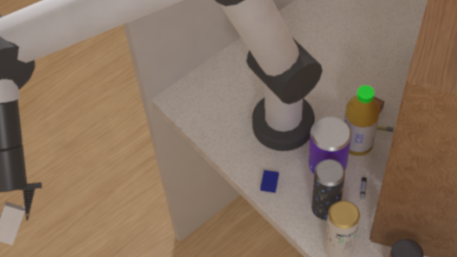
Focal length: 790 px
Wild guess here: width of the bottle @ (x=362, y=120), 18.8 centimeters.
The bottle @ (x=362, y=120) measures 6 centimeters across.
